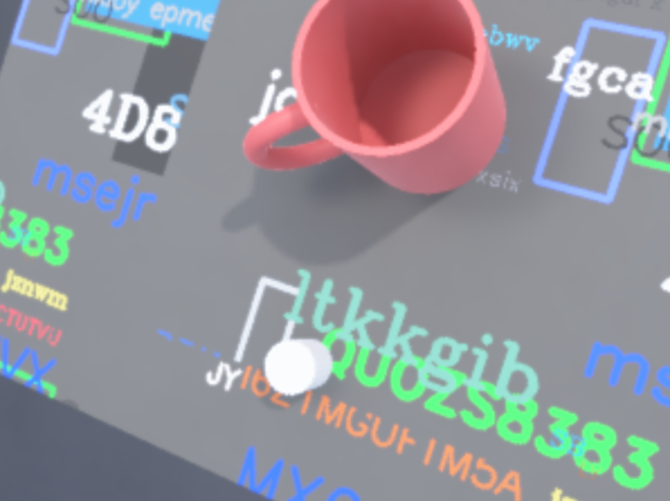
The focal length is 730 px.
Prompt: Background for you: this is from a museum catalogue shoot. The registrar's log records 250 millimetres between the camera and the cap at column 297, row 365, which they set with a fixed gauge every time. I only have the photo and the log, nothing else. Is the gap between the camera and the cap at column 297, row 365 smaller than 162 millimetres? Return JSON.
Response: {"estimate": false}

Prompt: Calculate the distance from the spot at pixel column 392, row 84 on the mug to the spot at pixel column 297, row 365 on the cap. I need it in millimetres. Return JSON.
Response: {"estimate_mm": 106}

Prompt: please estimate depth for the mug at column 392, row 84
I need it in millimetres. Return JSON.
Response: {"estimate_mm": 265}

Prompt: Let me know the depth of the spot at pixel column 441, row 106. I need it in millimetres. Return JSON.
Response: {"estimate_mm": 259}

